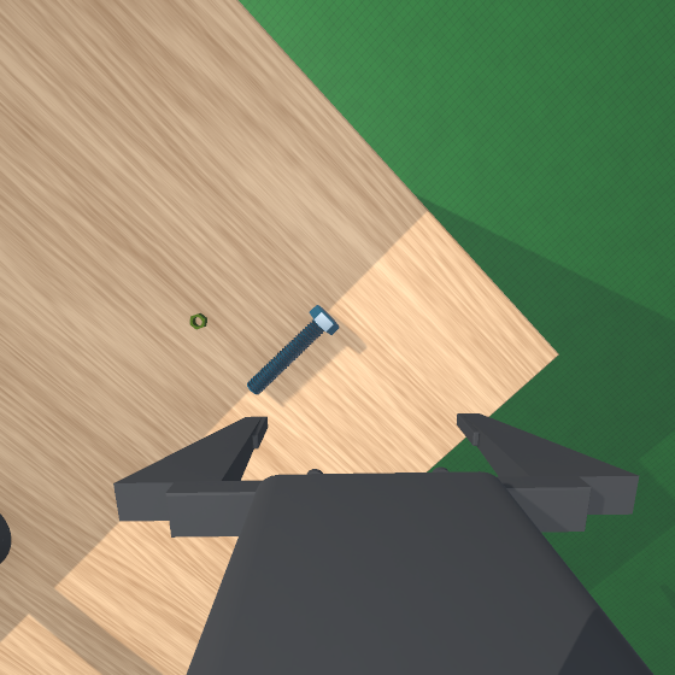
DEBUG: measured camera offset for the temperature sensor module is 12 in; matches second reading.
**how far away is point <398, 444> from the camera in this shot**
12.5 in

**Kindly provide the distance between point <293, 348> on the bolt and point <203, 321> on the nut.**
3.4 in

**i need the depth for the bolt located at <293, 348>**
11 in

